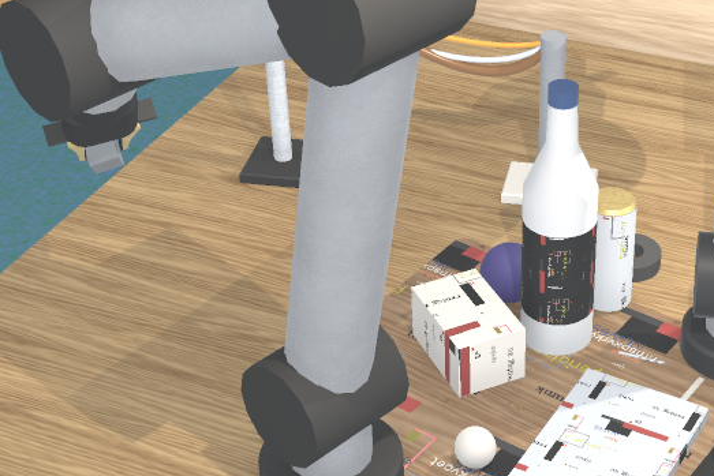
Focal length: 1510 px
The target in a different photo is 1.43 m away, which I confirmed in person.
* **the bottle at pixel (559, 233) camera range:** 1.5 m
